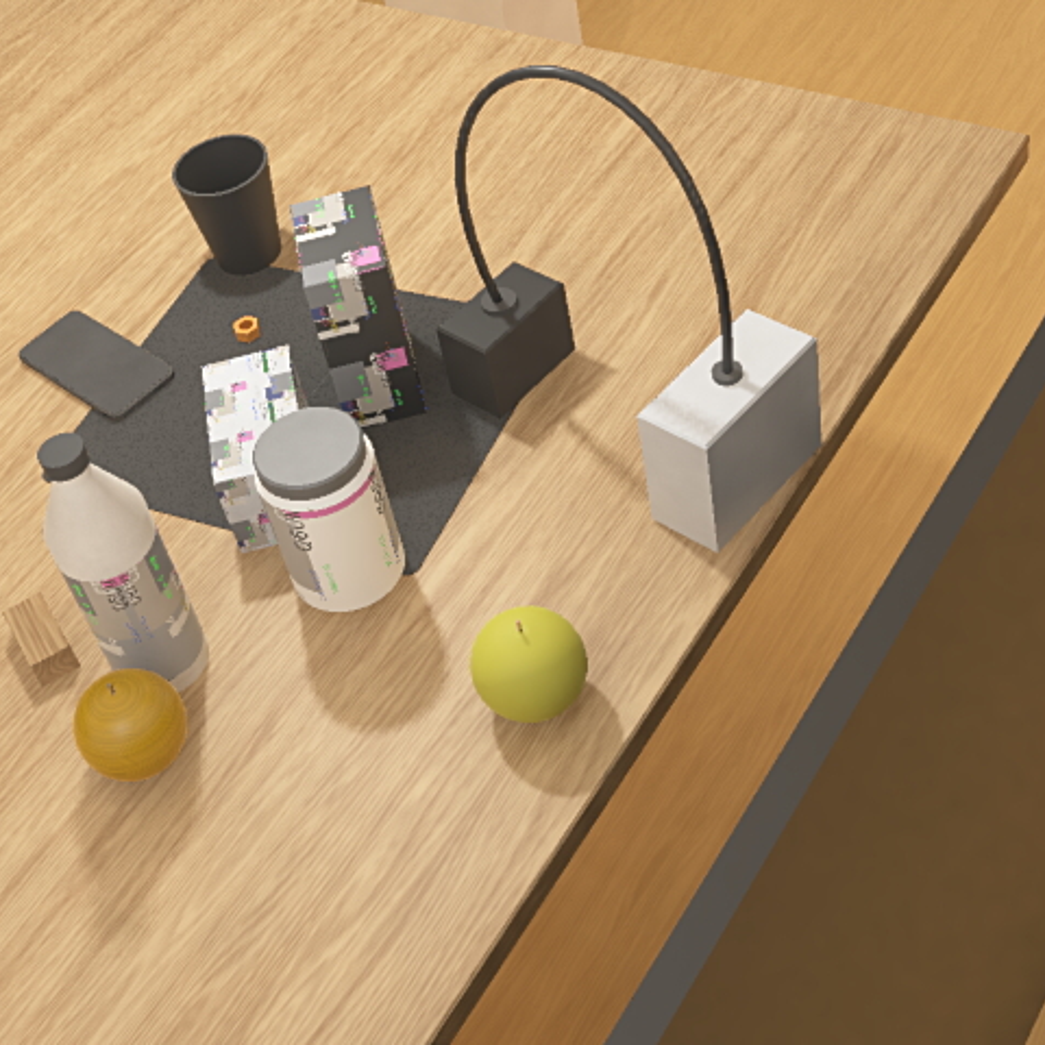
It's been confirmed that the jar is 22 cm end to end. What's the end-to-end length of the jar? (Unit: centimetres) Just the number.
22
